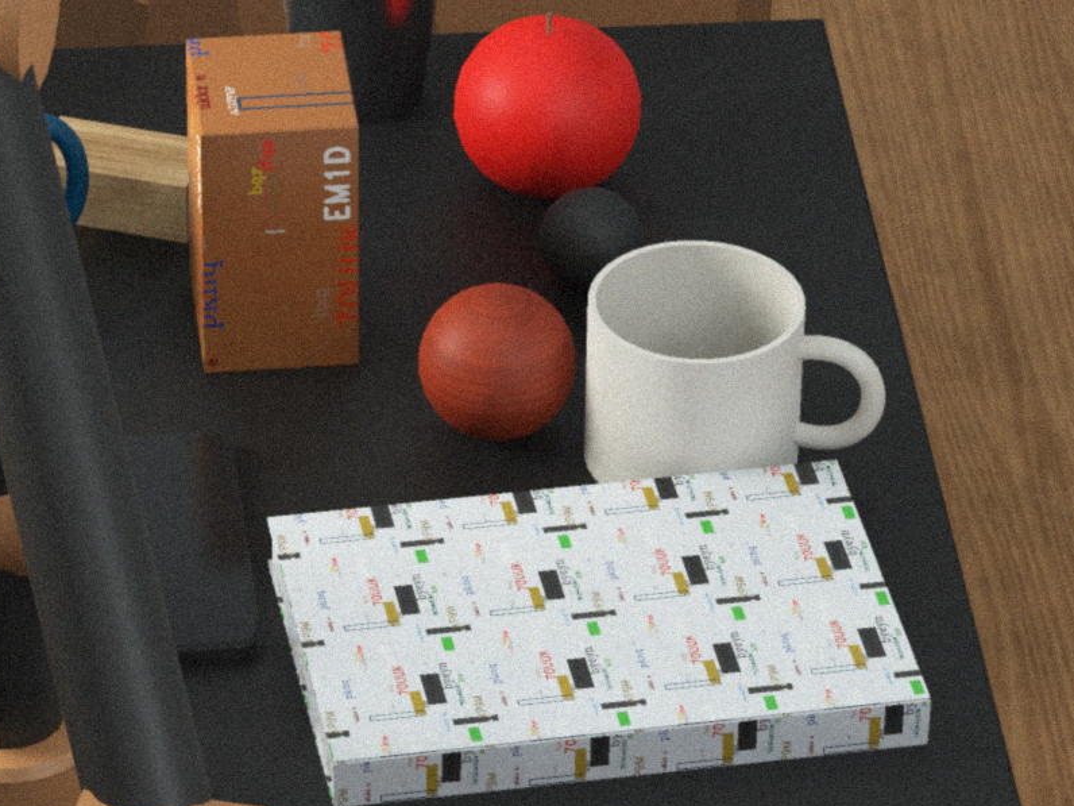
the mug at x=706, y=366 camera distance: 2.69 m
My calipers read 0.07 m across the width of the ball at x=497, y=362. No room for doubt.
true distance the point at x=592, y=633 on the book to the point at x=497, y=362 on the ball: 0.17 m
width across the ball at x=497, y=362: 0.07 m
